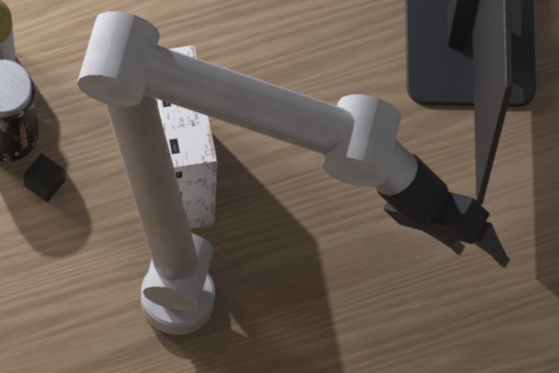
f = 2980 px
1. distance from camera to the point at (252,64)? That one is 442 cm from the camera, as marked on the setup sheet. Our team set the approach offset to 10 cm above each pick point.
You said it's 442 cm.
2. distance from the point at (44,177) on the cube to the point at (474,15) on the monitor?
67 cm
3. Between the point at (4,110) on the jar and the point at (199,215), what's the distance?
I get 32 cm.
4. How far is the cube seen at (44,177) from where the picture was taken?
It's 429 cm away.
